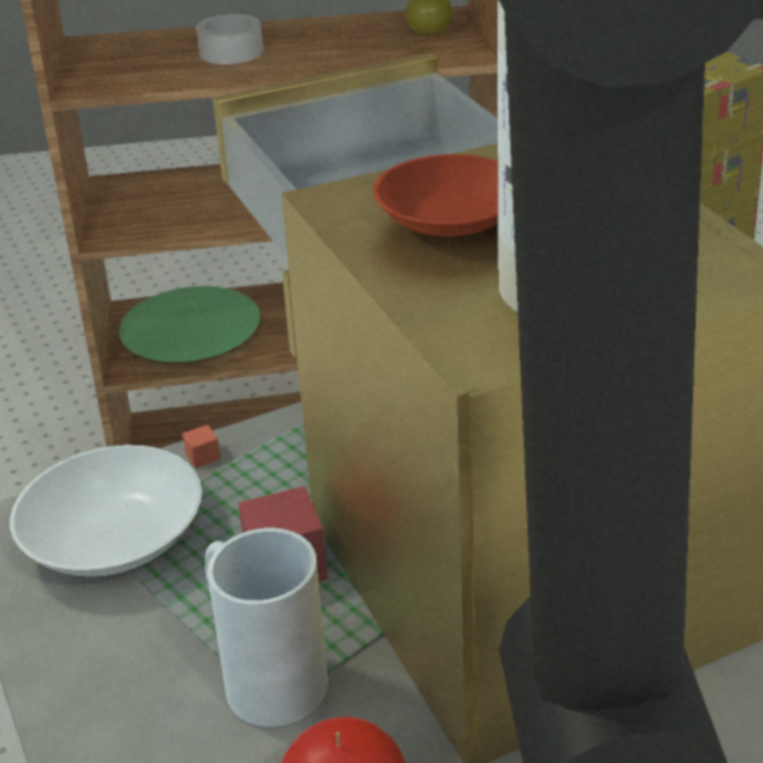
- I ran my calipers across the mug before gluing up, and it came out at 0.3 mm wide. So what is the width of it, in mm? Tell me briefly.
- Roughly 68 mm. The 0.3 mm figure must have the wrong number or unit.
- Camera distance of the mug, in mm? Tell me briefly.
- The camera is 842 mm from the mug.
